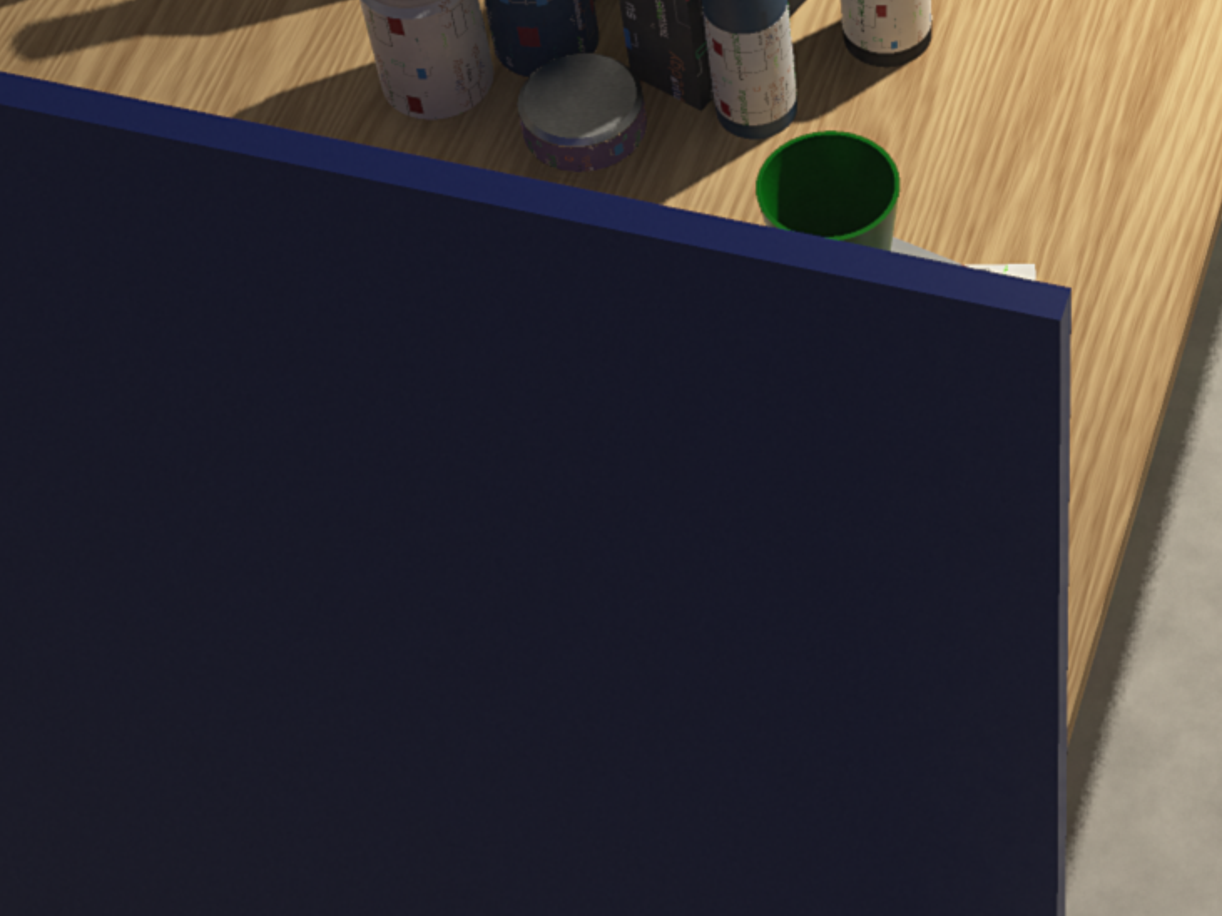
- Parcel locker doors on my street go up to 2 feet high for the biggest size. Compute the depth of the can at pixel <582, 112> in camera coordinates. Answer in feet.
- About 7 feet from the camera.
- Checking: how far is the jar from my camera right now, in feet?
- It's 7 feet away.
